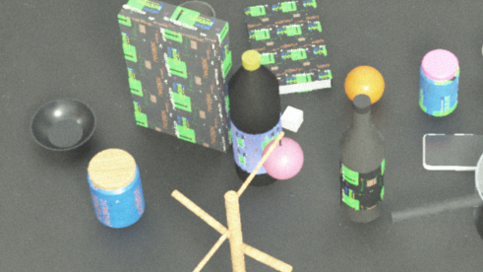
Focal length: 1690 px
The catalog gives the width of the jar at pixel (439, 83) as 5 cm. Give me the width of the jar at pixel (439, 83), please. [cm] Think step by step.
Real span = 5.0 cm, as given
There's nothing to calculate: the width is 5.0 cm.
